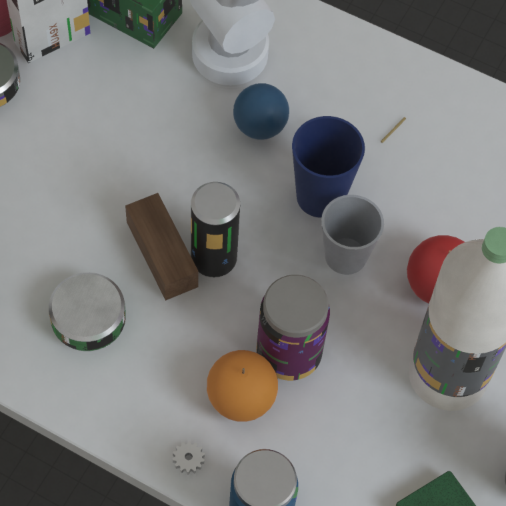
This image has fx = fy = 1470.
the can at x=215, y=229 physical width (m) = 0.05
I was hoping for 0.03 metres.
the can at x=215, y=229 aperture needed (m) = 0.05
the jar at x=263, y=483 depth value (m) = 1.45
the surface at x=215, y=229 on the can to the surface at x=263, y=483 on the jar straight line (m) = 0.28
